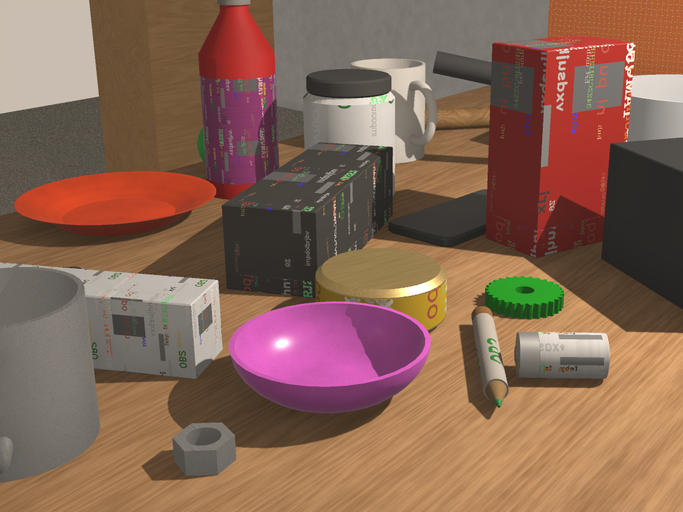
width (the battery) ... 2.5 centimetres
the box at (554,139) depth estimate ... 70 centimetres
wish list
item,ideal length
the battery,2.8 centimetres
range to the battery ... 52 centimetres
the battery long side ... 5.2 centimetres
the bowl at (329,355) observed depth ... 54.9 centimetres
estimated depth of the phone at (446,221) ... 78.7 centimetres
